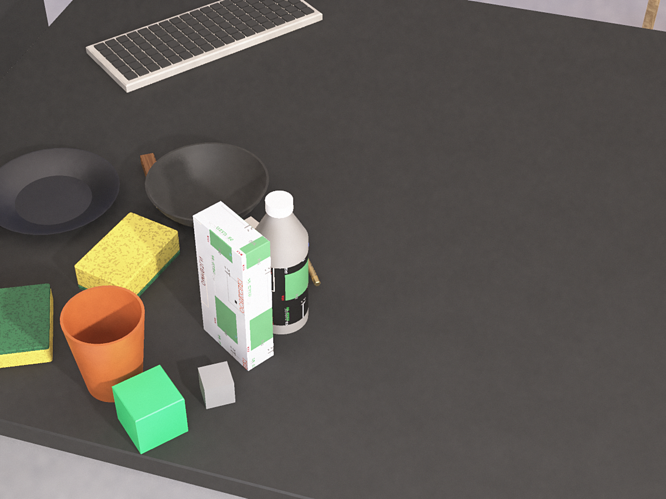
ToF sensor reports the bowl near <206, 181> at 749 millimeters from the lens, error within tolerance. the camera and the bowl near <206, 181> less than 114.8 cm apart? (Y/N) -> Y.
